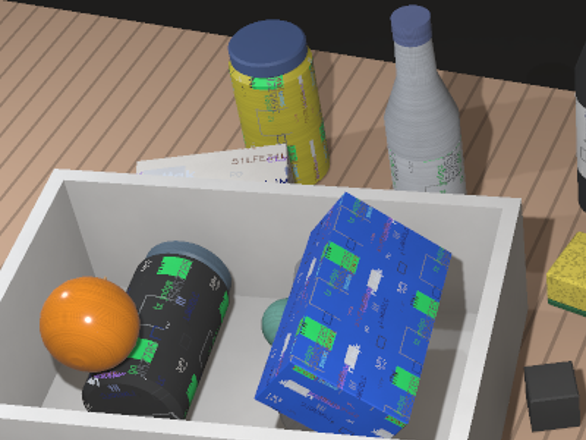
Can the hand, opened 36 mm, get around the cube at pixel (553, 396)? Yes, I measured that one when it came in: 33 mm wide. yes
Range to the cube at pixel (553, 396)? 1029 mm
